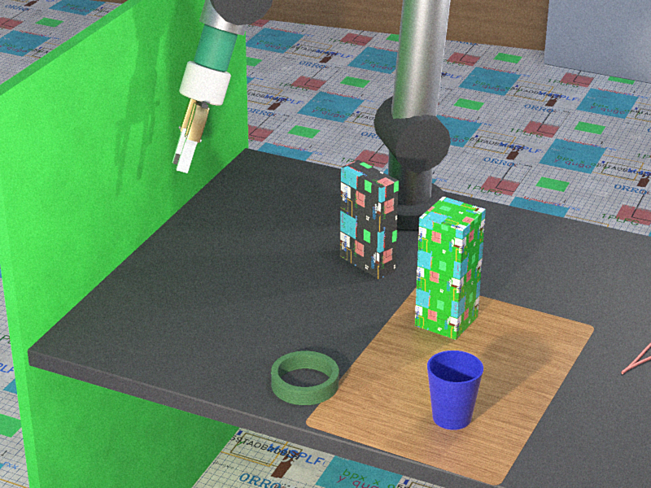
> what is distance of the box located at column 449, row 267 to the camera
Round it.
2.1 m
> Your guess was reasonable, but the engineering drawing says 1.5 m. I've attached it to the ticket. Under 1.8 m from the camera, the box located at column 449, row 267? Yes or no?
yes
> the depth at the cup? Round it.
1.4 m
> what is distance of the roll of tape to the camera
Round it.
1.4 m
